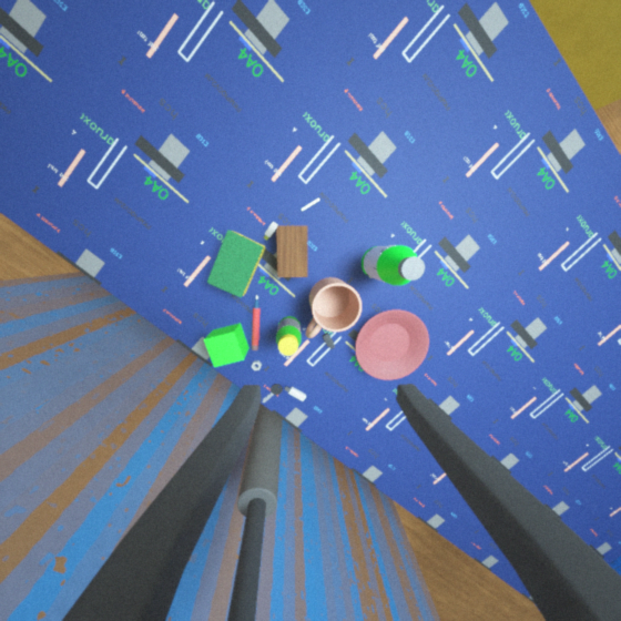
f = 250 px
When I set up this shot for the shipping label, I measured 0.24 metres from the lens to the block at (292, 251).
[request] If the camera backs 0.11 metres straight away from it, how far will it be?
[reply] 0.35 metres
